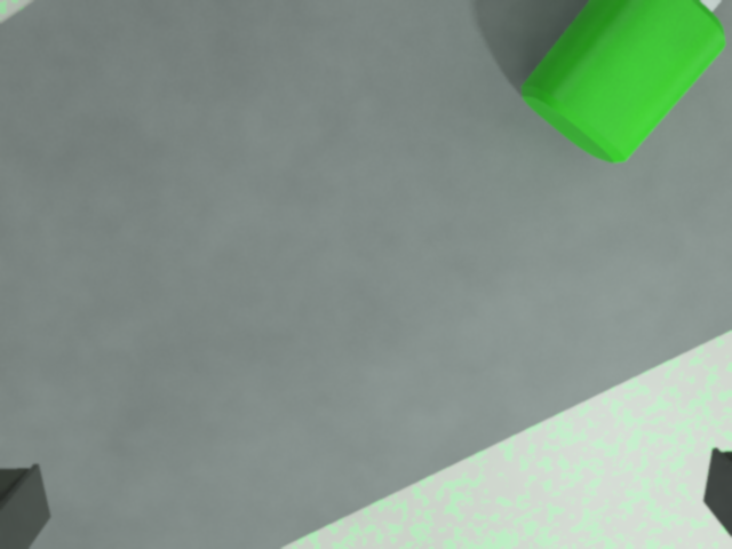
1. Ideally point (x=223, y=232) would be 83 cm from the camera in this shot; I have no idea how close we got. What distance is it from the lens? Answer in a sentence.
The camera is 22 cm from point (x=223, y=232).
